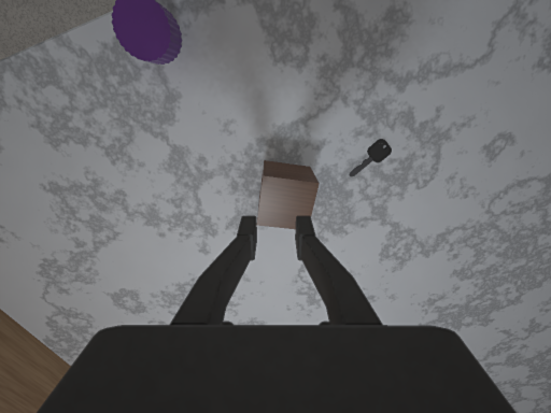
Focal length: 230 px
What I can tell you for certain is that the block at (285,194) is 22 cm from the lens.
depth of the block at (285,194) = 22 cm
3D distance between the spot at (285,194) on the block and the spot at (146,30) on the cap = 17 cm
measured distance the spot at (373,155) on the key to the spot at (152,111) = 23 cm
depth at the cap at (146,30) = 18 cm
